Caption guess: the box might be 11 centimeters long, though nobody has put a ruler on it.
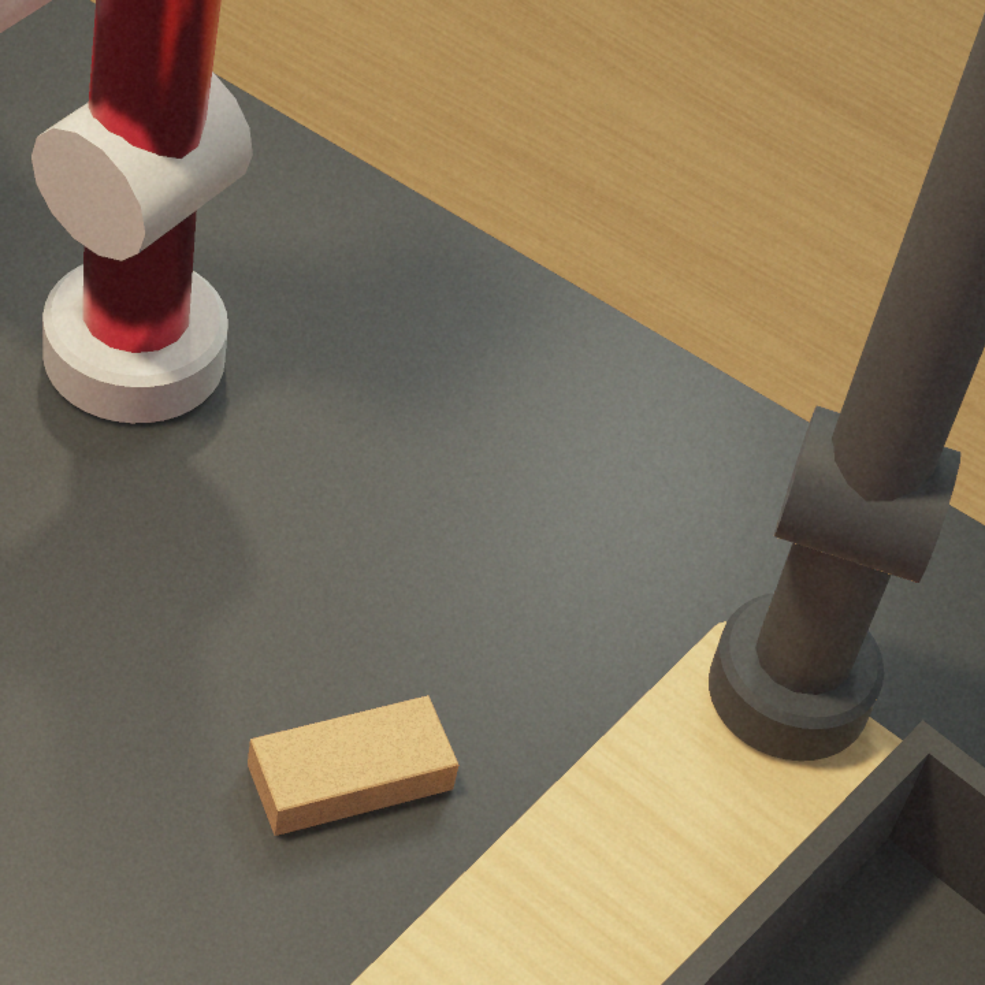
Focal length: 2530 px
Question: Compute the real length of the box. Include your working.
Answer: Depth: about 113.5 cm
Edge pixels: (257, 789), (446, 739)
Span in the image = sqrt((446 - 257)^2 + (789 - 739)^2) = 196 px
Physical span = depth * span in the image / focal length = 113.5 * 196 / 2530 = 8.8 cm
